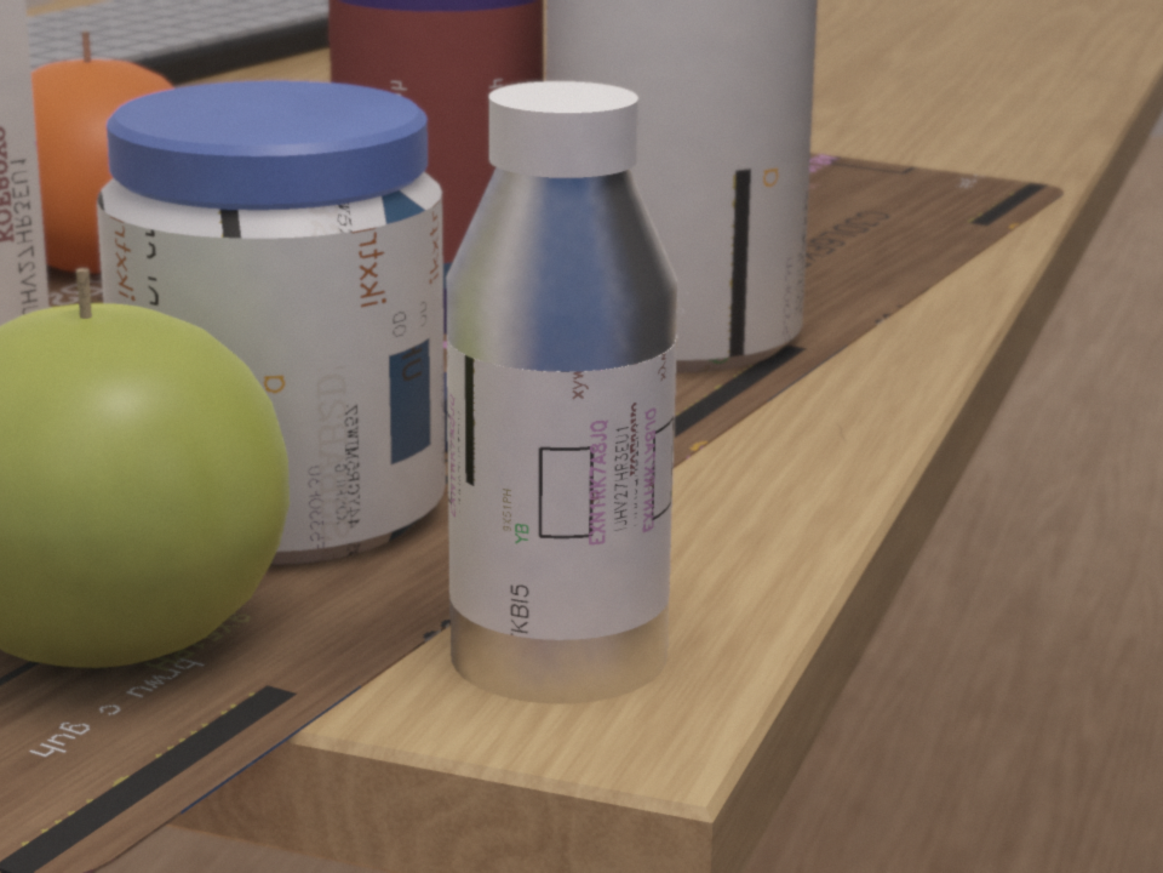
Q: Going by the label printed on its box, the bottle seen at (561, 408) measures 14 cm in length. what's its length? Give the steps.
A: Physical size ≈ 14.0 cm (your figure)
No estimate is needed, so the answer is 14.0 cm.
